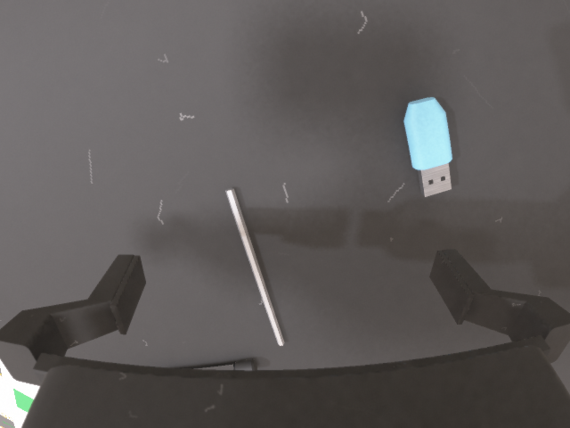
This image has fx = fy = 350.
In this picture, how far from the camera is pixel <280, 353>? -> about 6.9 inches
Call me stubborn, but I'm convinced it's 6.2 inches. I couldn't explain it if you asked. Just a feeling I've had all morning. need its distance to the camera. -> about 6.9 inches
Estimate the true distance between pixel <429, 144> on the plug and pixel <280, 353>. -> about 4.9 inches
